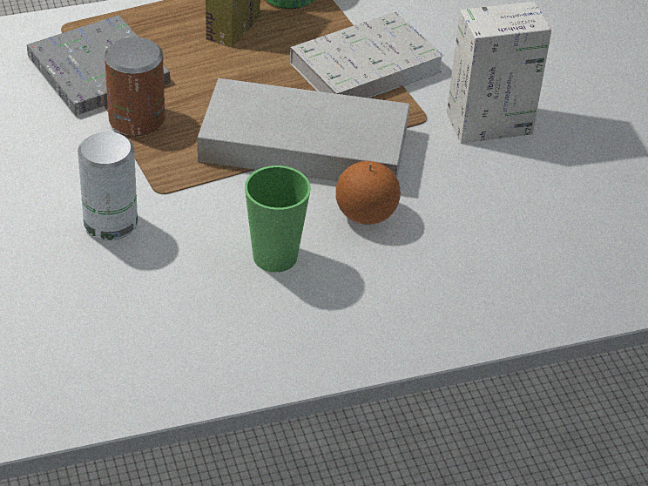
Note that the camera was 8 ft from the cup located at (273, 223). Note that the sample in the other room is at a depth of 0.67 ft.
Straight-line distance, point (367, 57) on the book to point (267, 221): 2 ft.
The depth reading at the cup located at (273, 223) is 8 ft.
